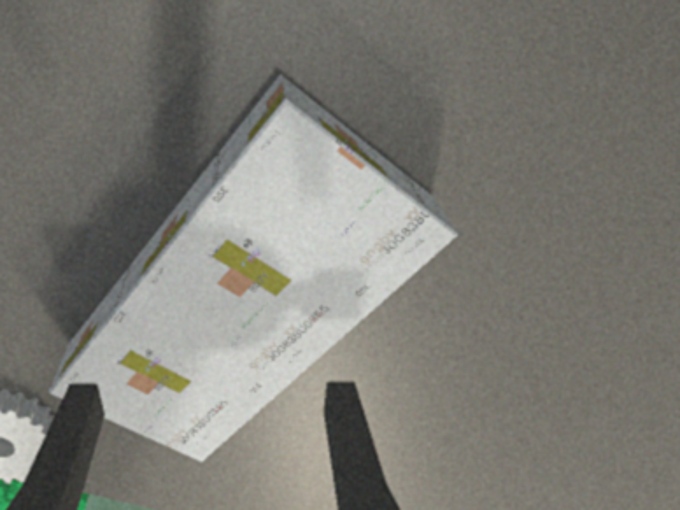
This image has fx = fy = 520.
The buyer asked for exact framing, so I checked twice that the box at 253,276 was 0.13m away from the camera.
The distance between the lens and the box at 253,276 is 0.13m.
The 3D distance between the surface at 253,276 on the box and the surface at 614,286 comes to 0.12m.
